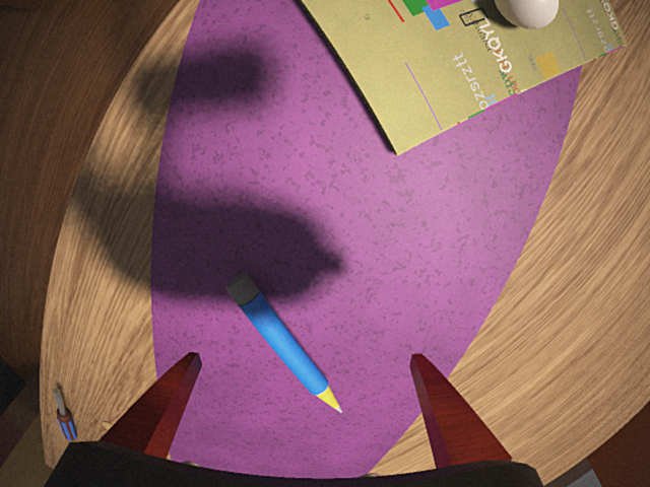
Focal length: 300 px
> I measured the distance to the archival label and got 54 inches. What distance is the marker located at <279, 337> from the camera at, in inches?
6.3 inches from the camera.
